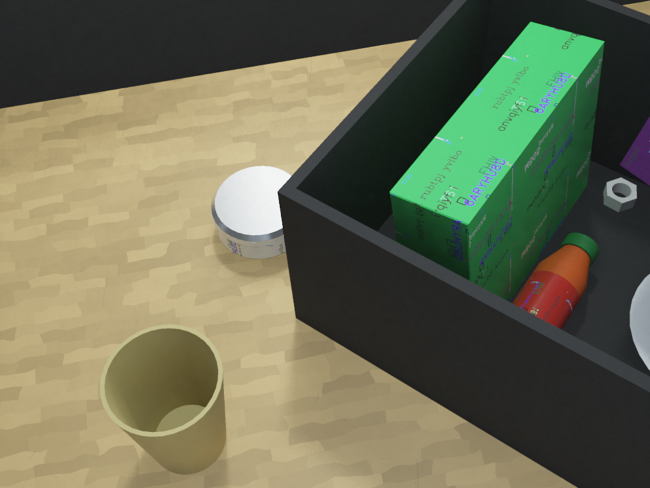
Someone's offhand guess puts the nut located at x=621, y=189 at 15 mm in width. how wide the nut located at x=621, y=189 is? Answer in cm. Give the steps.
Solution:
Depth ≈ 74.3 cm
Opposite edges: (605, 187), (635, 202)
Span in pixels = √((635 - 605)² + (202 - 187)²) = 34 px
Focal length ≈ 830 px
Physical span = depth · span in pixels / focal length = 74.3 · 34 / 830 = 3.0 cm
